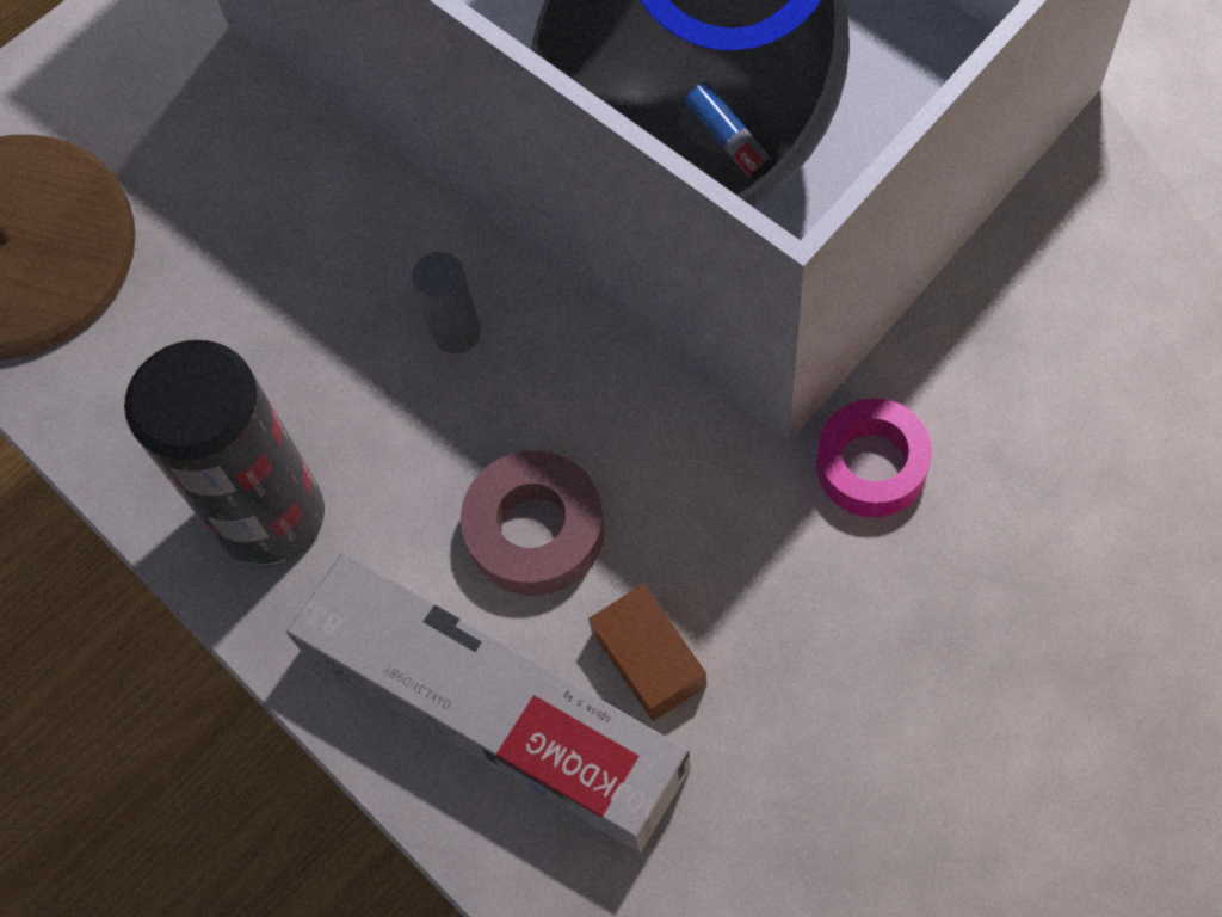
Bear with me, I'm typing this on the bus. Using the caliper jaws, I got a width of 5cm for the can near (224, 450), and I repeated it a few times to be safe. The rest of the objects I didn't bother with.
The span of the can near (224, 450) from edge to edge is 5cm.
